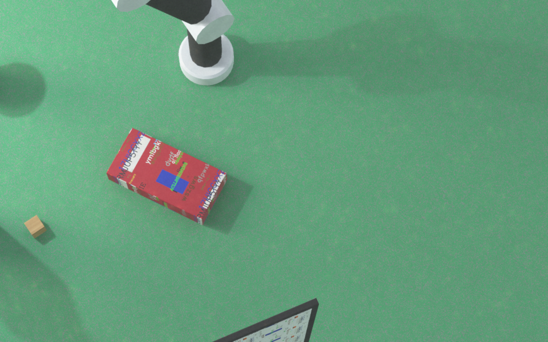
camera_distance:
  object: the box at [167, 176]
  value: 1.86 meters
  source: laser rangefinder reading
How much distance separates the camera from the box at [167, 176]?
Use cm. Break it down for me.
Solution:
Depth = 186.0 cm (as stated)
Answer: 186.0 cm
